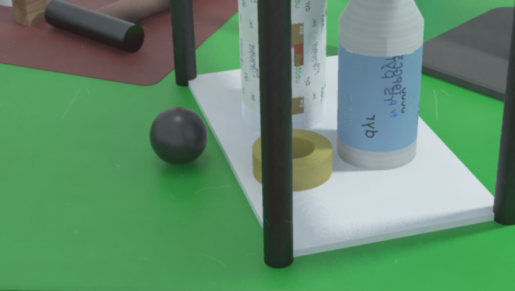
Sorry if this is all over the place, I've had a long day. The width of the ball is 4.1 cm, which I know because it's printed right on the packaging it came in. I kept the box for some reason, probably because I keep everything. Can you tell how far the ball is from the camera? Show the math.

Physical size: about 4.1 cm (your figure)
Opposite edges: (158, 115), (199, 156)
Size in pixels = sqrt((199 - 158)^2 + (156 - 115)^2) = 58 px
Focal length: about 1010 px
Distance from the camera = focal length * physical size / size in pixels = 1010 * 4.1 / 58 = 71.4 cm
